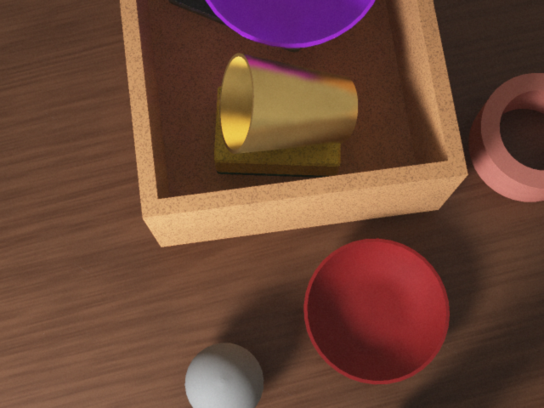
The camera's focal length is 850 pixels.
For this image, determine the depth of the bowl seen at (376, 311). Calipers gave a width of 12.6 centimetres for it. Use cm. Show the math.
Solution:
Real span = 12.6 cm, as given
Endpoints: (304, 311), (449, 311)
Span in the image = 449 - 304 = 145 px
Depth = focal length * real span / span in the image = 850 * 12.6 / 145 = 73.9 cm
